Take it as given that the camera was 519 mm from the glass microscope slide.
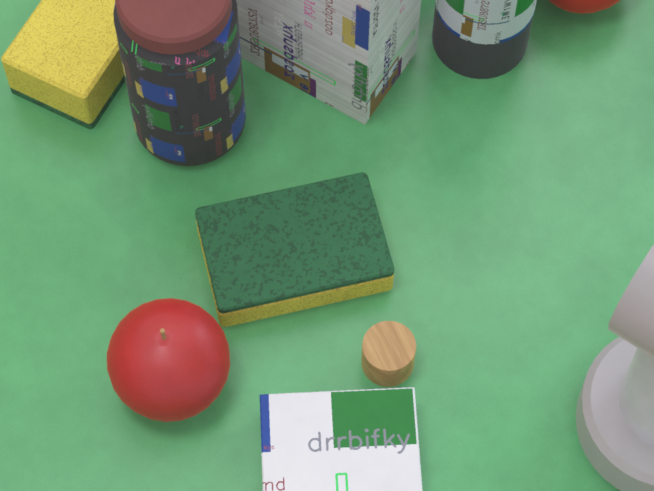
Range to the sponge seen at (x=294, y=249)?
around 990 mm

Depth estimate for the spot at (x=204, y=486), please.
around 956 mm

